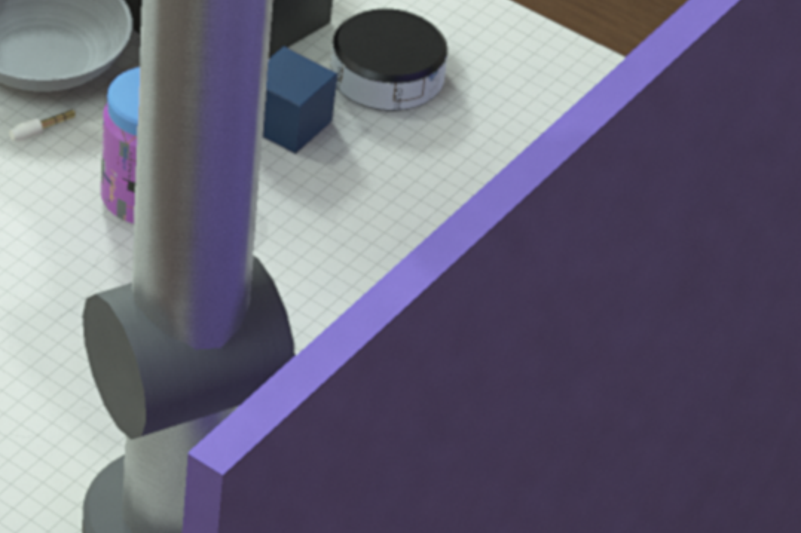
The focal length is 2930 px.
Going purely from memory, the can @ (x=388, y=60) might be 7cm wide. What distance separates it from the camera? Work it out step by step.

Actual span: about 8.3 cm
Edges: (332, 51), (445, 67)
Span in pixels = sqrt((445 - 332)^2 + (67 - 51)^2) = 114 px
Distance = focal length * actual span / span in pixels = 2930 * 8.3 / 114 = 213.3 cm
